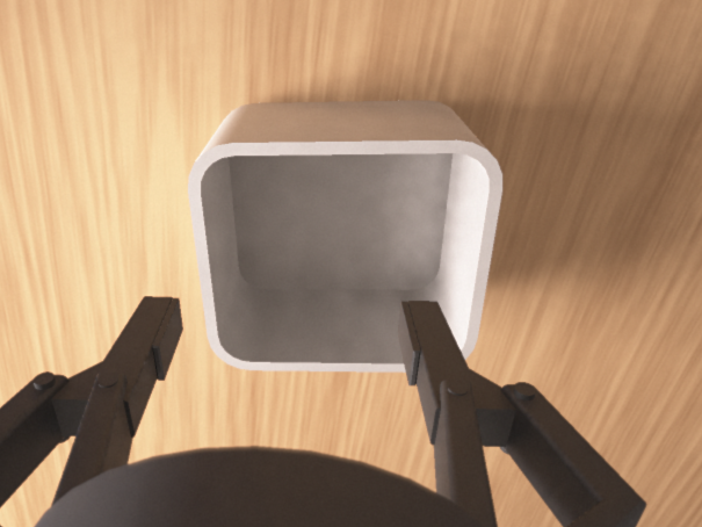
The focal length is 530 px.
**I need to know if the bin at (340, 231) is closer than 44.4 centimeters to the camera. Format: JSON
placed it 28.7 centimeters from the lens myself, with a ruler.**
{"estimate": true}

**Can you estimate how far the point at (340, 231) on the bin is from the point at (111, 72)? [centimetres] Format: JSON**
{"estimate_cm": 13.7}

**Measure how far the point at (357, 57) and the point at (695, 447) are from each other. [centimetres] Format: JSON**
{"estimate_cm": 33.5}

